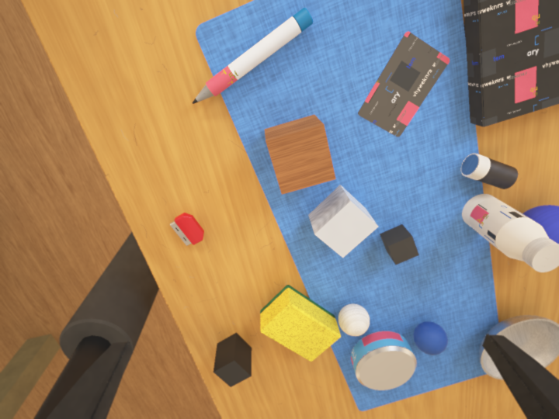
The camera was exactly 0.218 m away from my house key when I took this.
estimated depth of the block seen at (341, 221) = 0.341 m
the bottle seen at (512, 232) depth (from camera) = 0.326 m
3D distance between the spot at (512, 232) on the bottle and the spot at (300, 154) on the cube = 0.222 m
